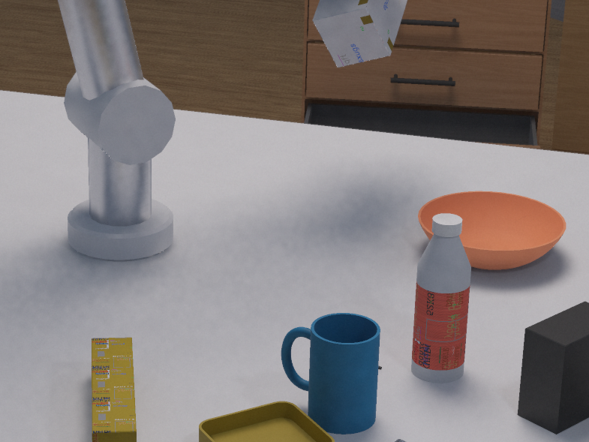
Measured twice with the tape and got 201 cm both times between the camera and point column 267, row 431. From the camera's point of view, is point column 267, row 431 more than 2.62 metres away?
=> No.
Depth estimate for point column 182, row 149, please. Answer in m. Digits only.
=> 2.77
